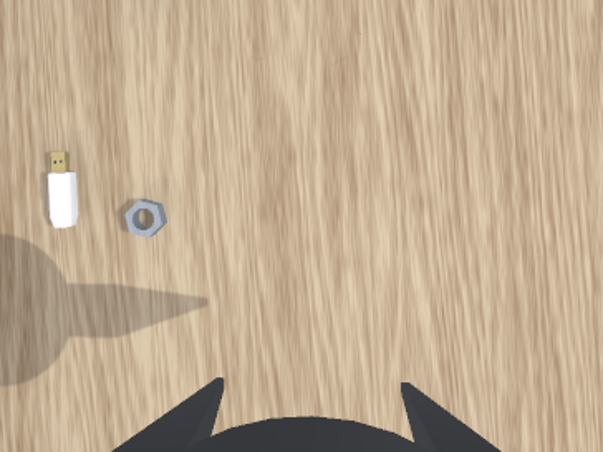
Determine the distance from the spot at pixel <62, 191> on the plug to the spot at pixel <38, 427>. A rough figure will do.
6 in

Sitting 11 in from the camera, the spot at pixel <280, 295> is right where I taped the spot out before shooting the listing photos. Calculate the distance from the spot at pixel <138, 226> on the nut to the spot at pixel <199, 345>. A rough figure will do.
3 in

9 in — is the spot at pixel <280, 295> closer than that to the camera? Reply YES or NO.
NO

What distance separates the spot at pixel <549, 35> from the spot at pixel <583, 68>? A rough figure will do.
1 in

